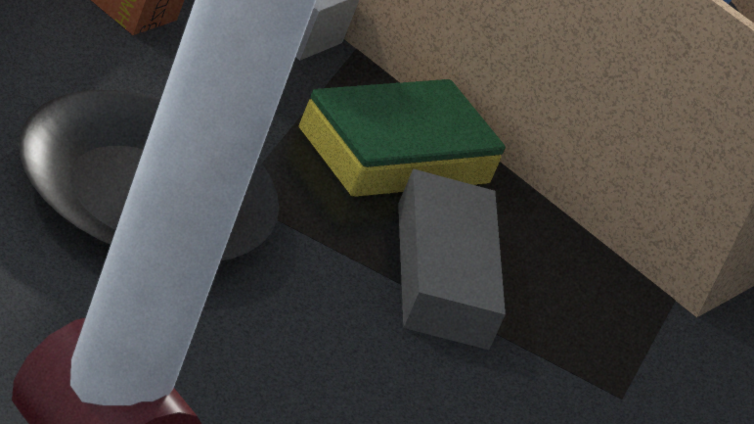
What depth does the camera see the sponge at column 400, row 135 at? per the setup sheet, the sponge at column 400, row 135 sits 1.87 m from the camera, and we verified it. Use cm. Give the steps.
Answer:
Depth: about 187.0 cm, as given
There's nothing to calculate: the depth is 187.0 cm.
